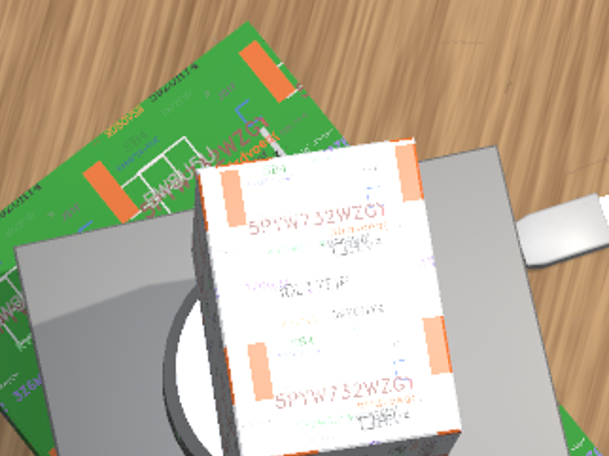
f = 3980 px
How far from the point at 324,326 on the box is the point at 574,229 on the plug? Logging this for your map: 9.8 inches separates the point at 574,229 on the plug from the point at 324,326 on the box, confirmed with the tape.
9.8 inches
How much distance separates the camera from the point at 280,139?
52.6 inches
